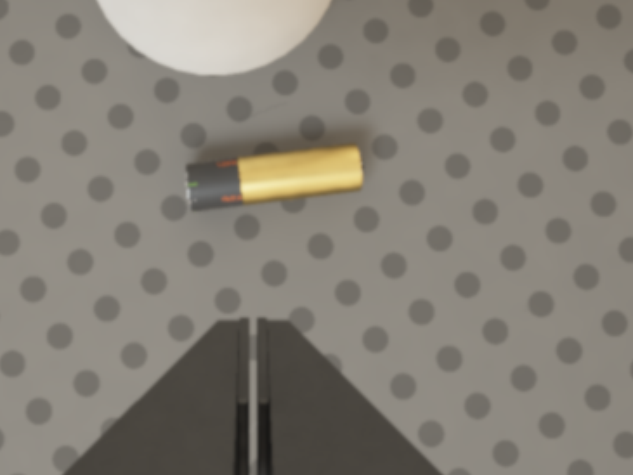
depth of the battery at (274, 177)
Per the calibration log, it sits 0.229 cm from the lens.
About 0.229 m, going by the photo. Is 0.229 cm a typo?
